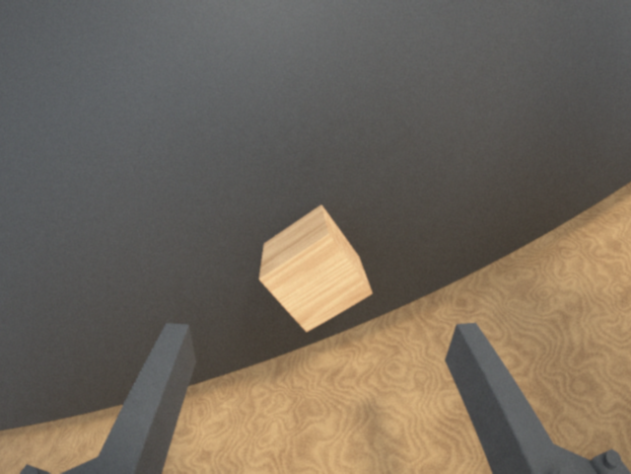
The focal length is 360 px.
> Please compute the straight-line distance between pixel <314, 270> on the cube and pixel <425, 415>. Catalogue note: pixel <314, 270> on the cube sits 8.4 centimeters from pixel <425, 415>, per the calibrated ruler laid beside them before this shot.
8.4 centimeters
